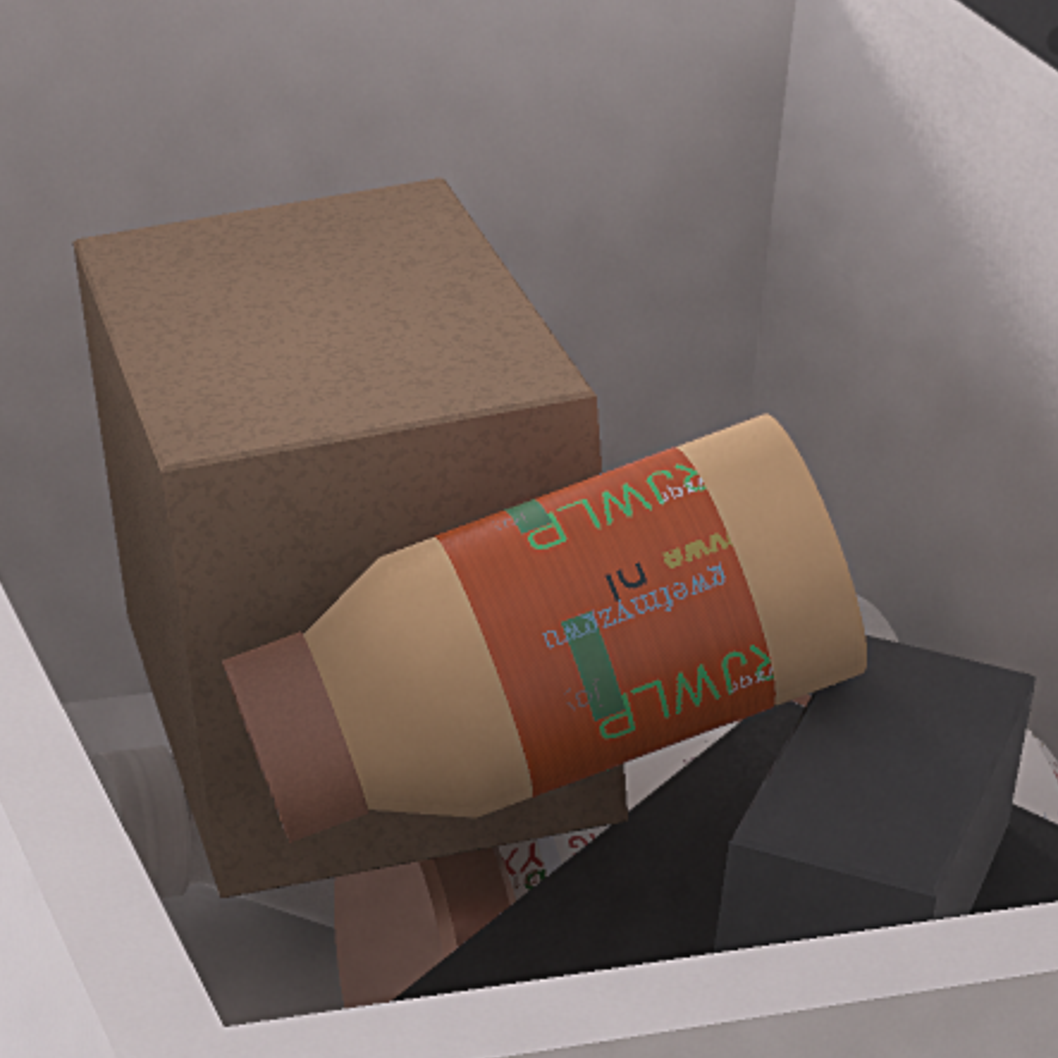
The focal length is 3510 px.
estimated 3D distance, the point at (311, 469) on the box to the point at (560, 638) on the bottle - 6 centimeters
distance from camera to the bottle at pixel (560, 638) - 52 centimeters
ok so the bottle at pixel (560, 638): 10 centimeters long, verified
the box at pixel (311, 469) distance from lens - 60 centimeters
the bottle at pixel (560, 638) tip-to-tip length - 10 centimeters
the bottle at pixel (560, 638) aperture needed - 5 centimeters
